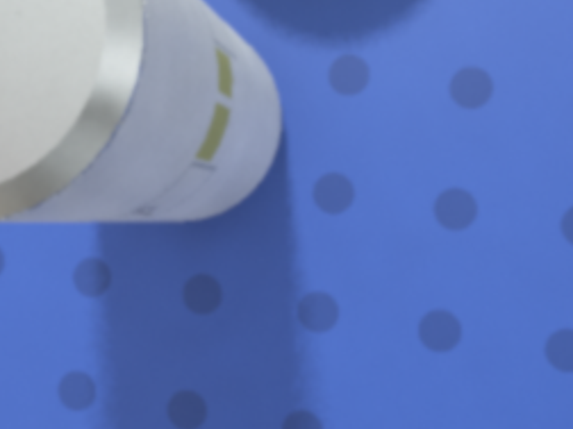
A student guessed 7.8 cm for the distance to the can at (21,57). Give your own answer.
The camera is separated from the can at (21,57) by 13 cm.
